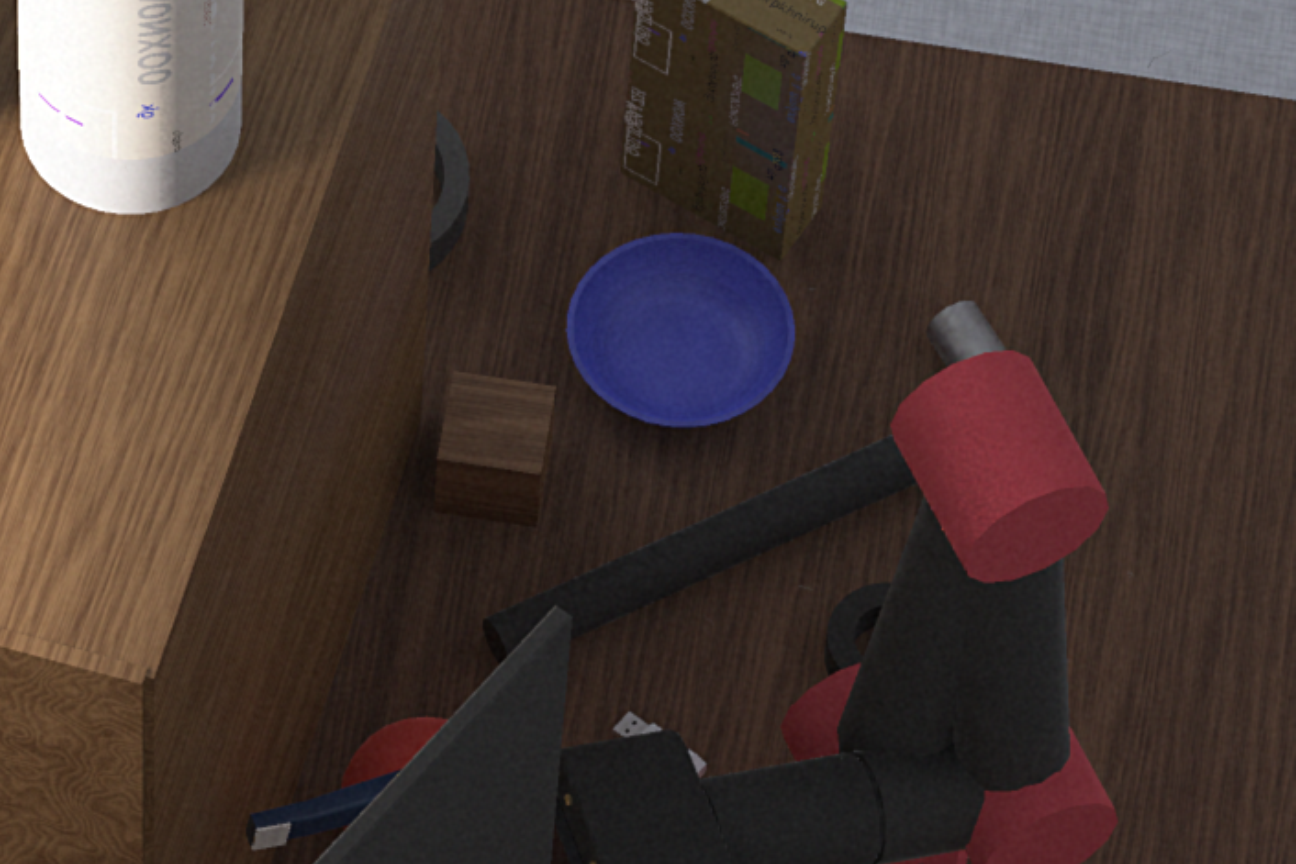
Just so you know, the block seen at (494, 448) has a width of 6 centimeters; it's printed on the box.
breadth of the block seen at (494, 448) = 6 centimeters
